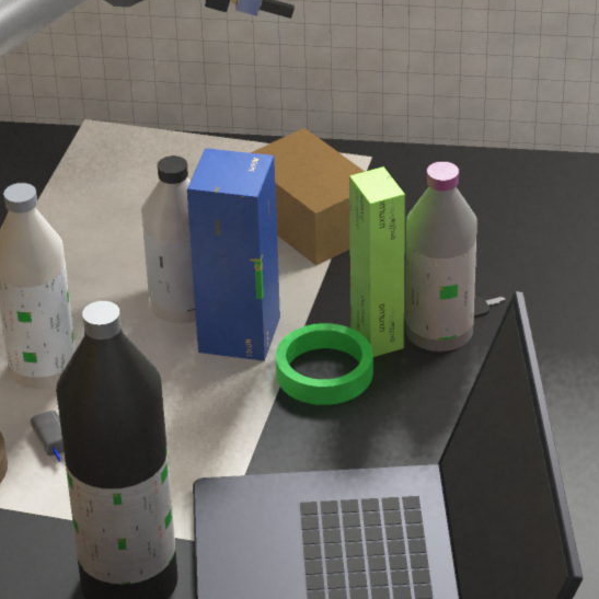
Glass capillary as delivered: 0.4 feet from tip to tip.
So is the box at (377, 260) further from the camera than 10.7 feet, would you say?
no
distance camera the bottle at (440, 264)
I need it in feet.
7.1 feet
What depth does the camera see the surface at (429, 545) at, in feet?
6.6 feet
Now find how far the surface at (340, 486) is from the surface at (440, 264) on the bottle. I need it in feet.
0.8 feet
